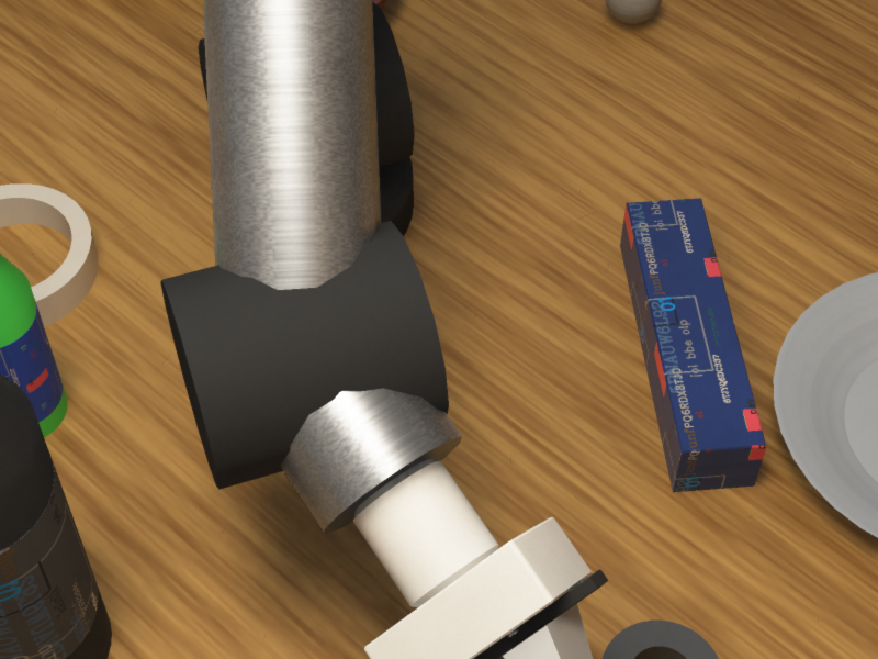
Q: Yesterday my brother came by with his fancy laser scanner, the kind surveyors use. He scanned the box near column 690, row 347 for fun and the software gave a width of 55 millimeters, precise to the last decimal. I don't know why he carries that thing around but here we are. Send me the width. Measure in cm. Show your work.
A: Actual span = 5.5 cm, as given
Answer: 5.5 cm
